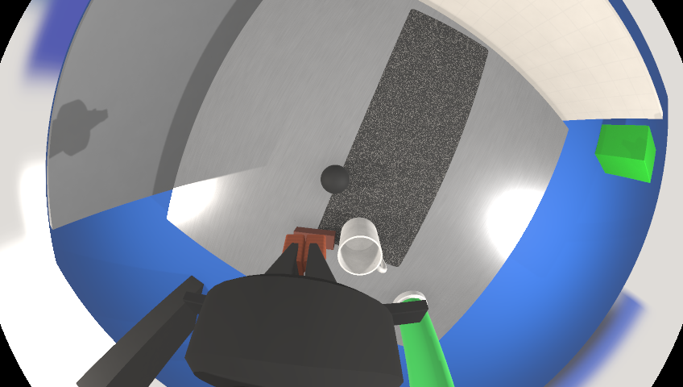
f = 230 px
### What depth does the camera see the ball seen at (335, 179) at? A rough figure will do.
about 41 cm

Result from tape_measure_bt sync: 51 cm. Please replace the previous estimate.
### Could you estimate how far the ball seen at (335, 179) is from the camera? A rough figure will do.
51 cm

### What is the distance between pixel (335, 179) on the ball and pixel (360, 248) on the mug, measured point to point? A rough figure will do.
about 22 cm

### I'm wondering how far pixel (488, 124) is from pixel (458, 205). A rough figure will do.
about 25 cm

